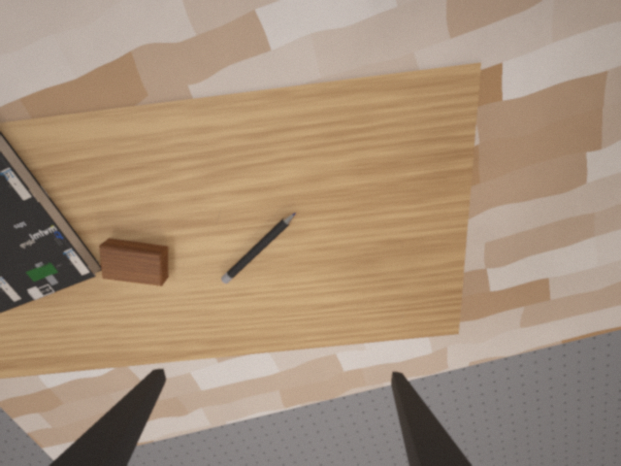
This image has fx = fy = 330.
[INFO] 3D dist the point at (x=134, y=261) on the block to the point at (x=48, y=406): 26.7 cm
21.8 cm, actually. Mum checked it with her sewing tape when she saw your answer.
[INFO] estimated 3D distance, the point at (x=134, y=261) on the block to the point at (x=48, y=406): 21.8 cm
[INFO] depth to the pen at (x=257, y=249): 25.5 cm
